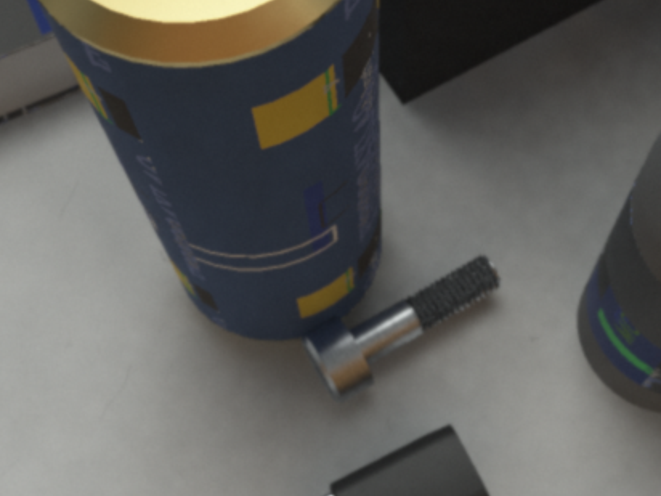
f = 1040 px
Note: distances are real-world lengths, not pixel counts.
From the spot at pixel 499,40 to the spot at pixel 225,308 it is 110 mm.
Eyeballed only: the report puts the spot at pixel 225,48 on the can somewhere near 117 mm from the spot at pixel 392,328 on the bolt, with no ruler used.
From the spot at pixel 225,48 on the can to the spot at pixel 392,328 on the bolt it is 119 mm.
